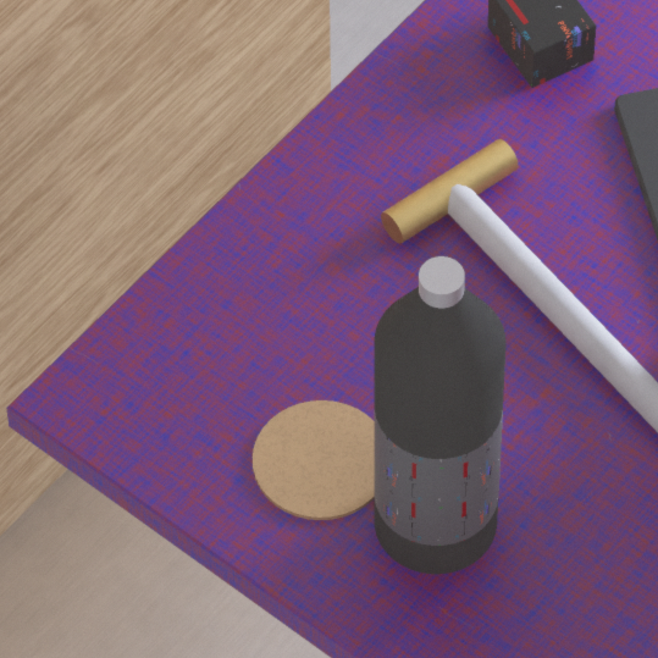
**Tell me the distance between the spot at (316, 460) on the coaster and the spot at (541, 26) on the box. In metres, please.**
~0.4 m

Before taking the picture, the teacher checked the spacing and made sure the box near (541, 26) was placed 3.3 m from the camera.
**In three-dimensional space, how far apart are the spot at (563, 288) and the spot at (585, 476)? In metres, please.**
~0.16 m

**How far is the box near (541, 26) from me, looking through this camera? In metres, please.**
3.3 m

